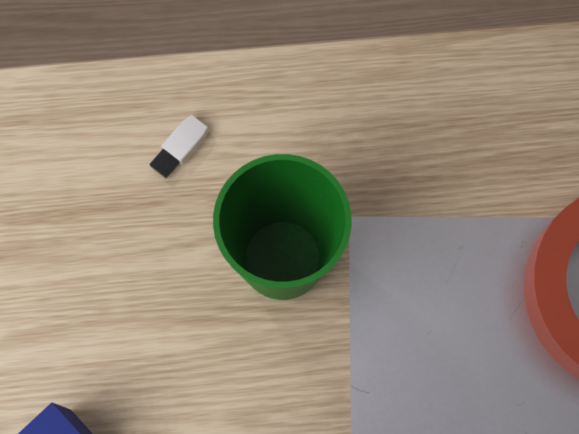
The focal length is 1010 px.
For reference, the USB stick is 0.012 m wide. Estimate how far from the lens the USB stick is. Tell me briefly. The depth is 0.418 m.
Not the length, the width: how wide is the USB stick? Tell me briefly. 0.012 m wide.
